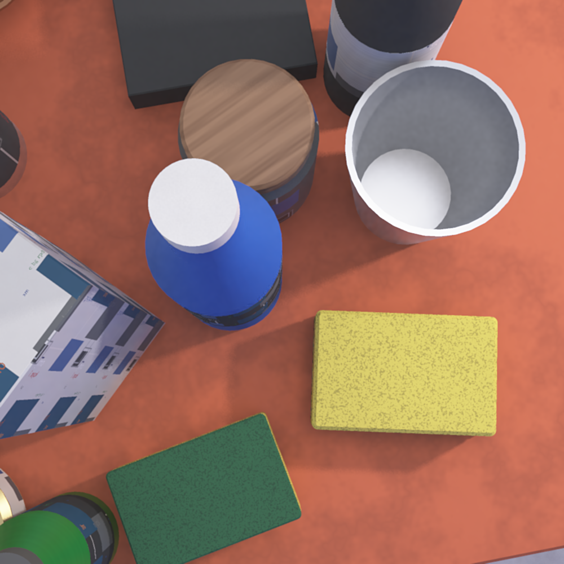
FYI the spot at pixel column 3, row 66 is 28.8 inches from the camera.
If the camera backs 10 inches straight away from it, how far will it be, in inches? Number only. 38.8
